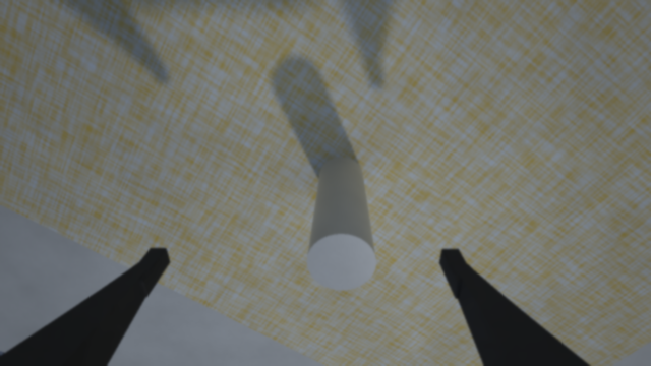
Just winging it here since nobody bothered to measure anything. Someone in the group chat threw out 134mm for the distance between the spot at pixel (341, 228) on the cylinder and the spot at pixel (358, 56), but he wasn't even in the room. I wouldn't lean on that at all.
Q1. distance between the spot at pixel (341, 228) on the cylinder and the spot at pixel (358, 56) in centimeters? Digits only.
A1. 9.8

